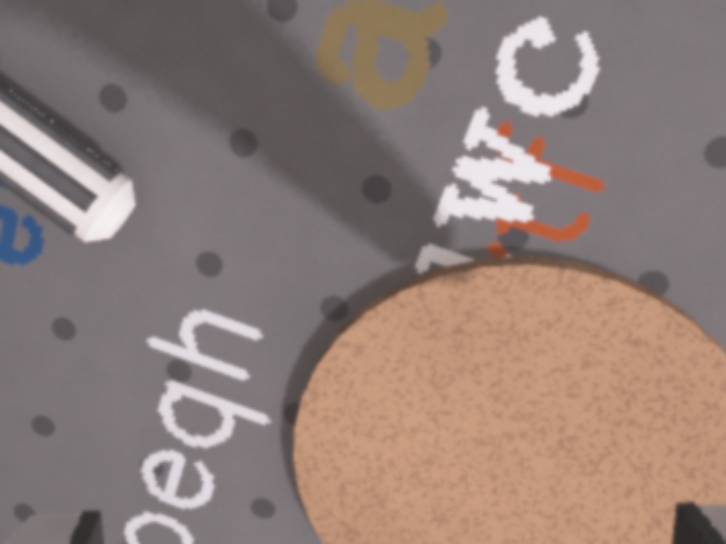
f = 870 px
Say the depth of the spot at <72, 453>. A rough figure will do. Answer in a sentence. Along the camera's viewing axis, the spot at <72, 453> is 18 cm out.
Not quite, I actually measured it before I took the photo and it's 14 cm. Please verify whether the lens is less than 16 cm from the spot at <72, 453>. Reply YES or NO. YES
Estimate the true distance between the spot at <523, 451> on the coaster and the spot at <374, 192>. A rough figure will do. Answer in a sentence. A straight line from the spot at <523, 451> on the coaster to the spot at <374, 192> would be 4 cm long.
